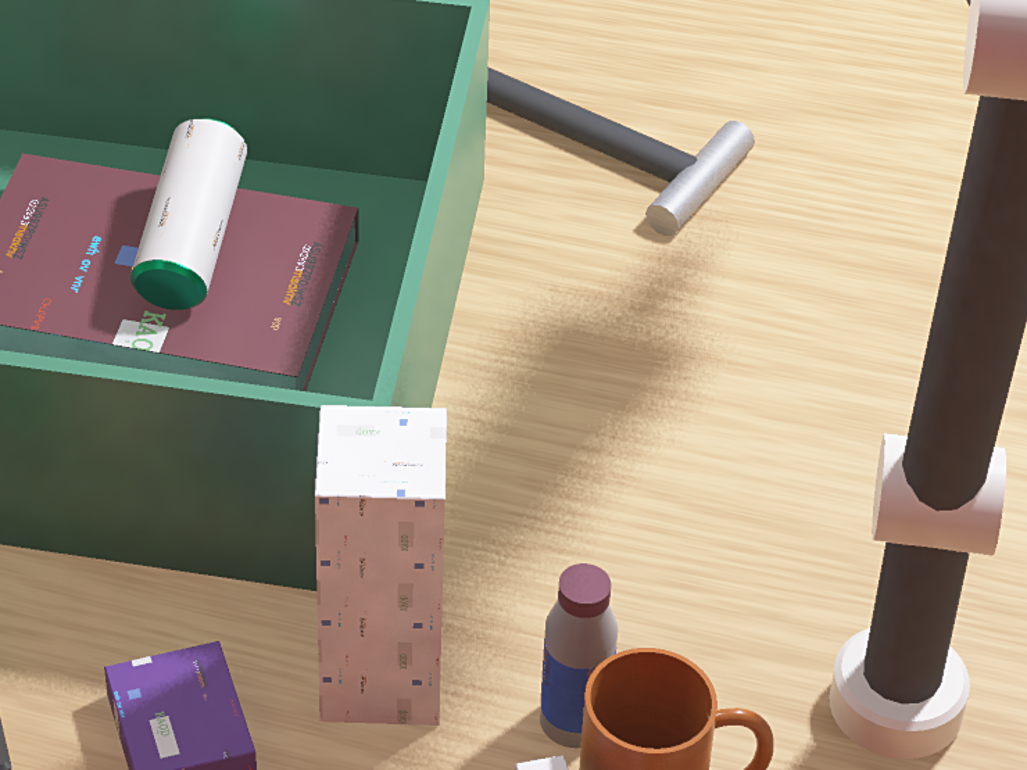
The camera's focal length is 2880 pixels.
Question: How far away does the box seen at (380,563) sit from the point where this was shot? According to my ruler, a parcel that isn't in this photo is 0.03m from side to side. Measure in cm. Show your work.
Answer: Real size ≈ 7.1 cm
Opposite edges: (316, 563), (441, 566)
Apparent size = √((441 − 316)² + (566 − 563)²) = 125 px
Depth = focal length × real size / apparent size = 2880 × 7.1 / 125 = 163.6 cm
